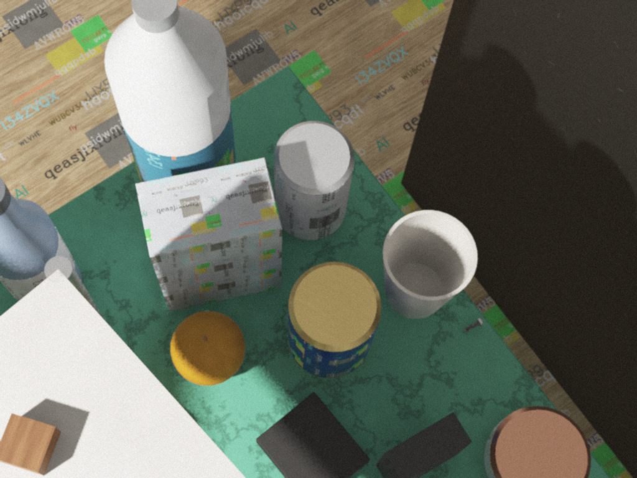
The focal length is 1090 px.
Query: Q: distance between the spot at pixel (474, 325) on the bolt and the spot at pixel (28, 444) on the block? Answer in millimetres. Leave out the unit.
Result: 462
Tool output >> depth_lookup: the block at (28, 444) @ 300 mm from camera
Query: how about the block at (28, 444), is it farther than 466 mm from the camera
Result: nope
